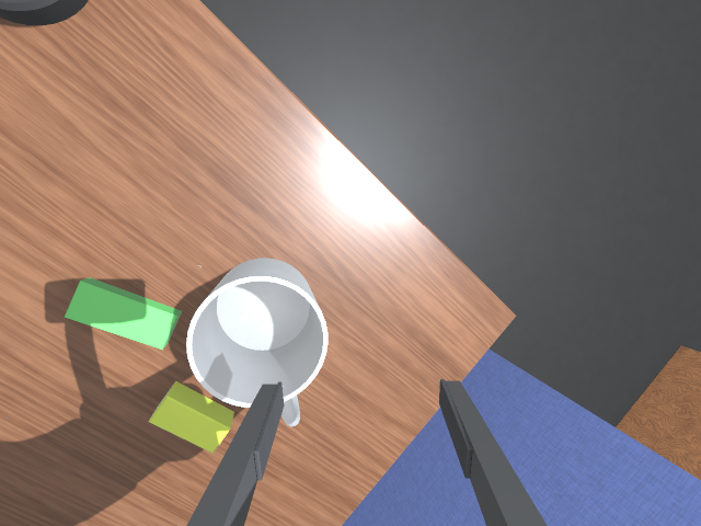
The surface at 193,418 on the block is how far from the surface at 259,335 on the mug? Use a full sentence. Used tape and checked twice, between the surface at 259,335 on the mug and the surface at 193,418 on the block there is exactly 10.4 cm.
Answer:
The direct distance between the surface at 259,335 on the mug and the surface at 193,418 on the block works out to 10.4 cm.
